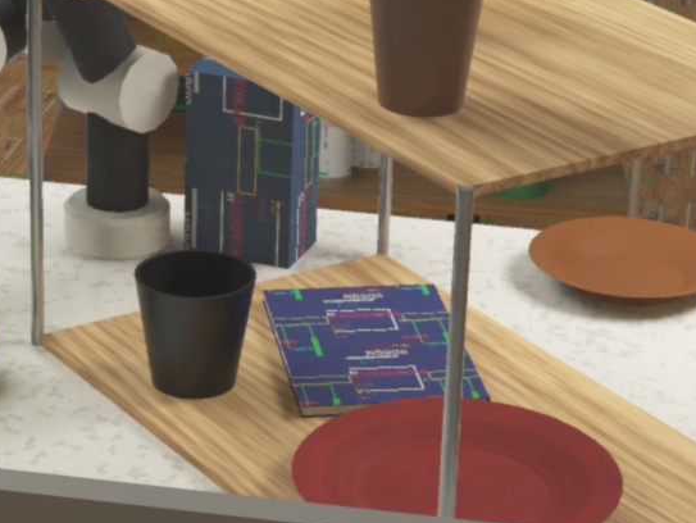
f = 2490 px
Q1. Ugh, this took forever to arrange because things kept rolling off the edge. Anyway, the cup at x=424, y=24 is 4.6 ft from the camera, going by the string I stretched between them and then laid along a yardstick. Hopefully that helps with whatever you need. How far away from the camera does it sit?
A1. 4.6 ft.

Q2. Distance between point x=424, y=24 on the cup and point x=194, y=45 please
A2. 0.7 ft.

